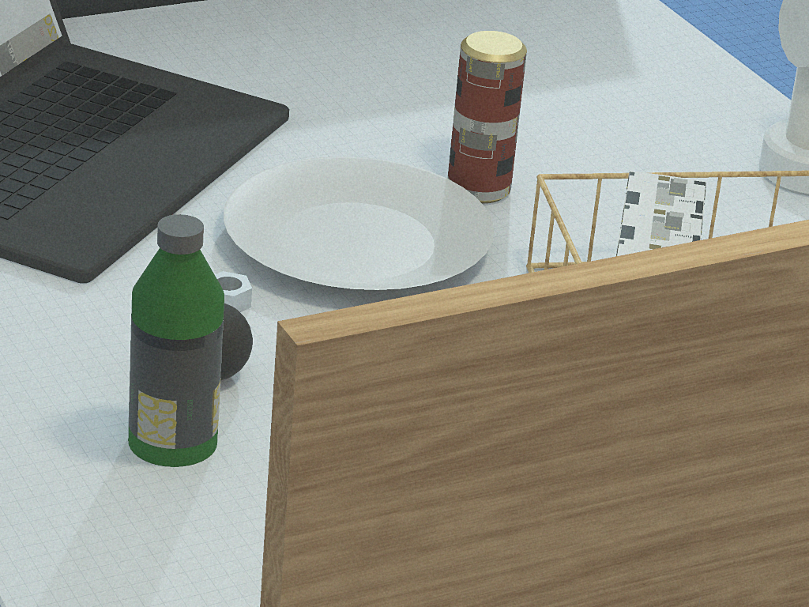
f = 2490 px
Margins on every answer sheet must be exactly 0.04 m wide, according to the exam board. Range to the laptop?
About 2.05 m from the camera.
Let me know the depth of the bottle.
Depth: 1.63 m.
